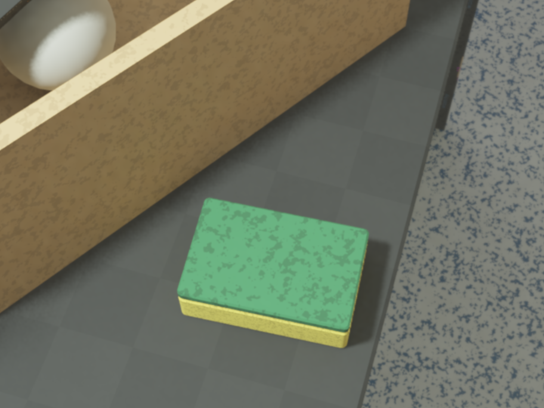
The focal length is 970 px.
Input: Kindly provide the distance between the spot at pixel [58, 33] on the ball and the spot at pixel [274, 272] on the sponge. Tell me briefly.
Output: 16.9 cm or so.
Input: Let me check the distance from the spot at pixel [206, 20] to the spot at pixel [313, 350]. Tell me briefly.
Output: Around 17.1 cm, point to point.
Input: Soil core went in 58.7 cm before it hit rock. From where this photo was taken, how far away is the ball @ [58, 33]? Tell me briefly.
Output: 51.1 cm from the camera.
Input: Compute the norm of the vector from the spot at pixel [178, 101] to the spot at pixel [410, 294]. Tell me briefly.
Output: It comes to 105.5 cm.
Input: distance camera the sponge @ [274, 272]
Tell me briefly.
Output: 48 cm, roughly.
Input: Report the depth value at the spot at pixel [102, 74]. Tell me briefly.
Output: The camera is 42.5 cm from the spot at pixel [102, 74].
